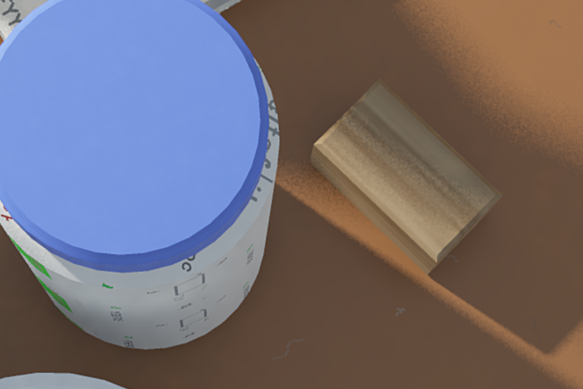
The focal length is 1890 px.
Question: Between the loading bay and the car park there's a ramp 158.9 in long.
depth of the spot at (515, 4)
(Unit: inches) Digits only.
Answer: 22.3

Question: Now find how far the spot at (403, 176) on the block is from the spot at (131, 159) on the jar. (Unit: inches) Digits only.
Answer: 5.7

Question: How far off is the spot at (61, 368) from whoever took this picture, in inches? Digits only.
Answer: 21.3

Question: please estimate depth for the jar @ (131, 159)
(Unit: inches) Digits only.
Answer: 15.7

